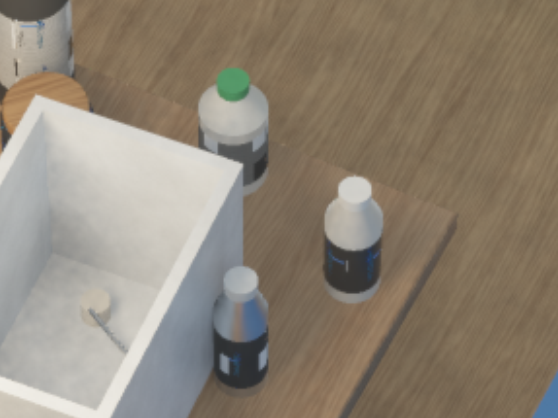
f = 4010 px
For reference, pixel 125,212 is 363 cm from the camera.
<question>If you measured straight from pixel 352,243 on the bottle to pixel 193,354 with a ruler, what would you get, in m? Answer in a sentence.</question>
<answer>It comes to 0.18 m.</answer>
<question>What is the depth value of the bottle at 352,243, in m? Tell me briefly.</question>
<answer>3.63 m from the camera.</answer>
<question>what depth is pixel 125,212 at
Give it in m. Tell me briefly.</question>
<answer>From what you told me, 3.63 m.</answer>
